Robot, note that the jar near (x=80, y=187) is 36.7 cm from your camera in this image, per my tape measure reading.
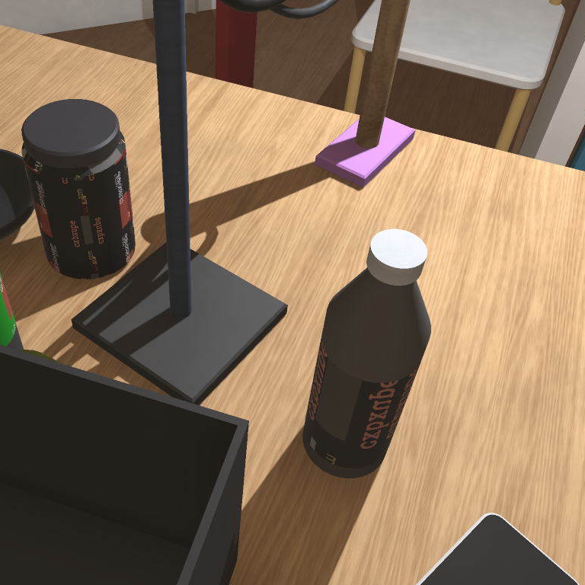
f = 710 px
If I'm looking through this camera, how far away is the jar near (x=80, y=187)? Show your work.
Distance = 36.7 cm (from the question)
Answer: 36.7 cm
